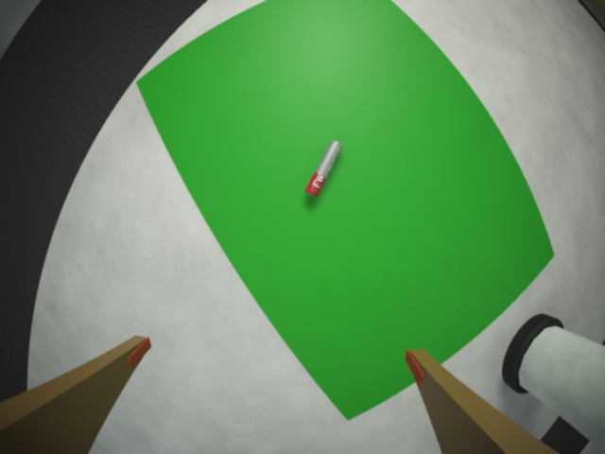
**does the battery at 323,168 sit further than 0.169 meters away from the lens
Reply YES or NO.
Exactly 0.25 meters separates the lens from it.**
YES

